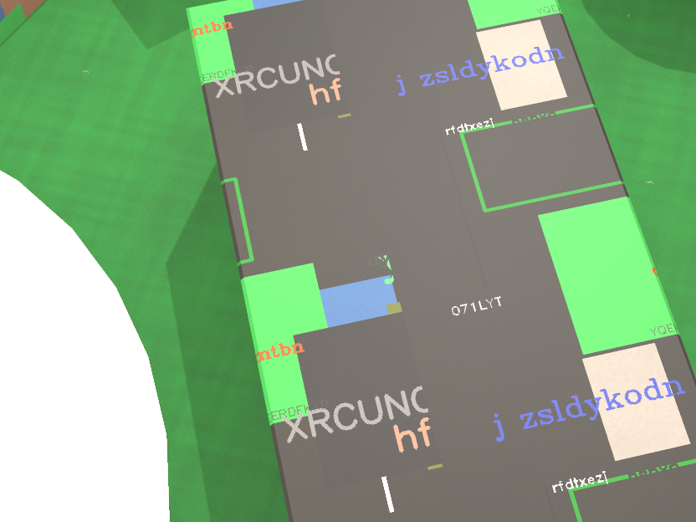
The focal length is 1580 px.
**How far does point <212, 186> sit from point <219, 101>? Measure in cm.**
7 centimeters

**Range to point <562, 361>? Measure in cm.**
33 centimeters

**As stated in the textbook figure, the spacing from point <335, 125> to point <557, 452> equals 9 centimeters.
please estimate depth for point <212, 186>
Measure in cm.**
41 centimeters

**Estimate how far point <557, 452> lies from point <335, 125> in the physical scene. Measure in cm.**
9 centimeters

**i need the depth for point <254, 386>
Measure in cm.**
38 centimeters

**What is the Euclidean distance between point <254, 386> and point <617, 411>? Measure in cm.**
11 centimeters

